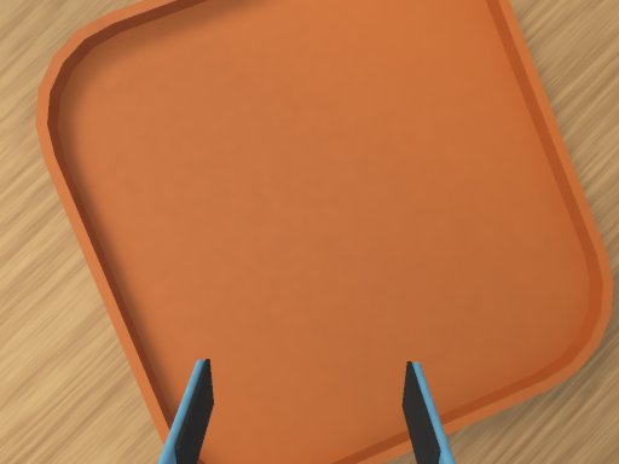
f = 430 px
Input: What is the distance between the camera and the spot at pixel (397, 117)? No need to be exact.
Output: The depth is 0.24 m.
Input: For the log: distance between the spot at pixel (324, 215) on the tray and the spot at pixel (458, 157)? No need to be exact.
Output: About 0.08 m.
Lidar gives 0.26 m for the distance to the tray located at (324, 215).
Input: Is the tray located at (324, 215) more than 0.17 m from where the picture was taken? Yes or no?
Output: Yes
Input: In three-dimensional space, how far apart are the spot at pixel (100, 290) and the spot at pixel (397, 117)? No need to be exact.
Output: Straight line: 0.2 m.
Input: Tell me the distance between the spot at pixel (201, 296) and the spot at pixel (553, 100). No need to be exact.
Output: Straight line: 0.25 m.
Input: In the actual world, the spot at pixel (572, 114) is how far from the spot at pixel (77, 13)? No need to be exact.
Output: I get 0.31 m.
